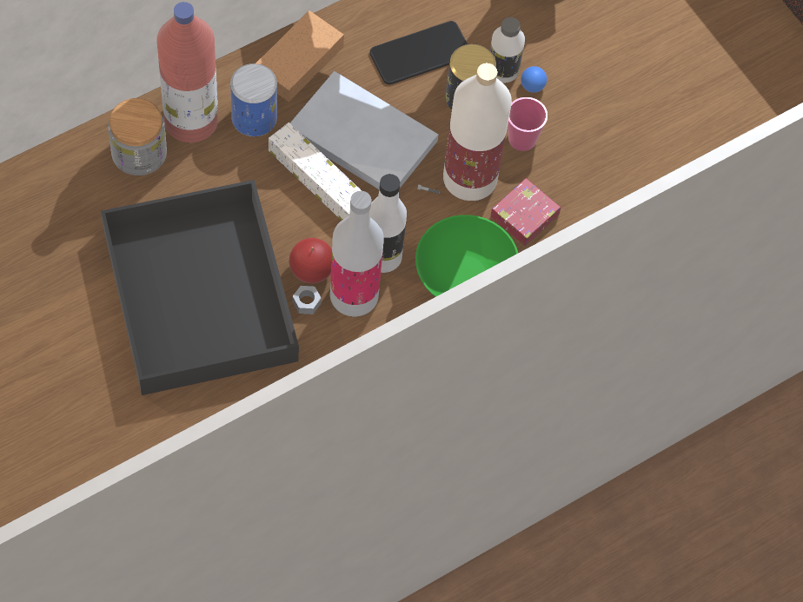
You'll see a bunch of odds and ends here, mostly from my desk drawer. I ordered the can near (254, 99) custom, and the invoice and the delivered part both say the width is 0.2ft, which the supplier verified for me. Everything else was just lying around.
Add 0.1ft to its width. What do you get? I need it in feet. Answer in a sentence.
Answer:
That would be 0.3ft.
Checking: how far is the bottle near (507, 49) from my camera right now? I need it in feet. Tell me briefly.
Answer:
9.6ft.
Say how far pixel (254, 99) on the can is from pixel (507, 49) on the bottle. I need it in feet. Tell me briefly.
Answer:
Straight line: 1.2ft.
